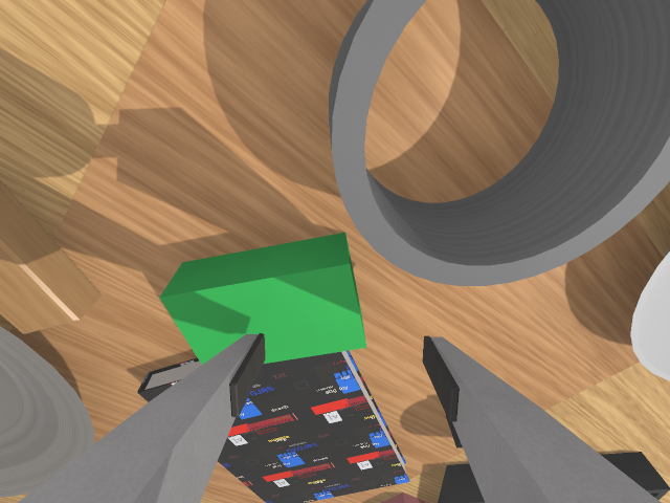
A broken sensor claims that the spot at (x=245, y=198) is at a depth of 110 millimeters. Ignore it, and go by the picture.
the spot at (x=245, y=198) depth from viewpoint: 135 millimeters
